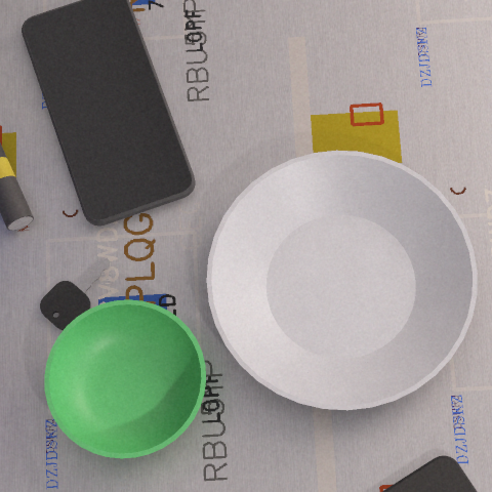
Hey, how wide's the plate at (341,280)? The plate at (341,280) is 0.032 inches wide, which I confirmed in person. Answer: It looks closer to 6.6 inches, so I'd double-check that 0.032 inches.
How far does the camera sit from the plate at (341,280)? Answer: 37.4 inches
